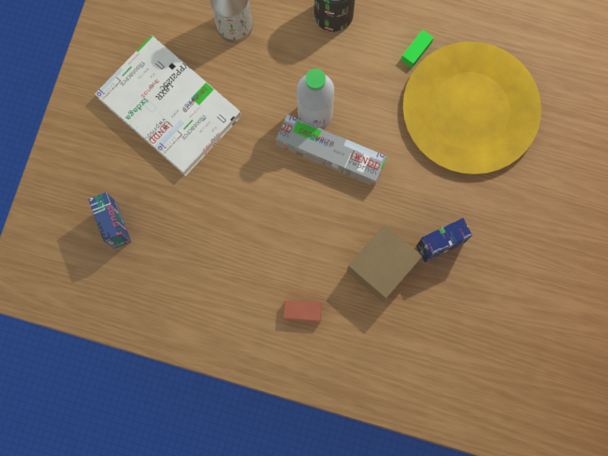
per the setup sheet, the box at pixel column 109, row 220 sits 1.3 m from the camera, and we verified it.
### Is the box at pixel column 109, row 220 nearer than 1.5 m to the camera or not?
Yep.

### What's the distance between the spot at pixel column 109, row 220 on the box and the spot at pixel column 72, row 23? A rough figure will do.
It comes to 0.9 m.

